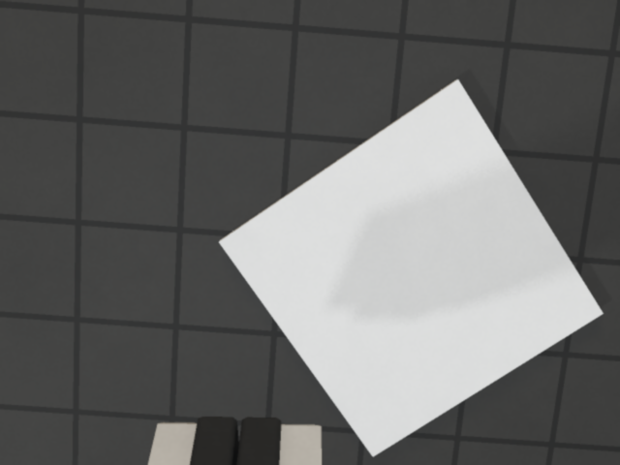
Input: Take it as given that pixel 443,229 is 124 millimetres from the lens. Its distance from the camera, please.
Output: 124 millimetres
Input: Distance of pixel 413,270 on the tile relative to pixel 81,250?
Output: 67 millimetres
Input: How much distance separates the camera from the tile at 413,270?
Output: 125 millimetres
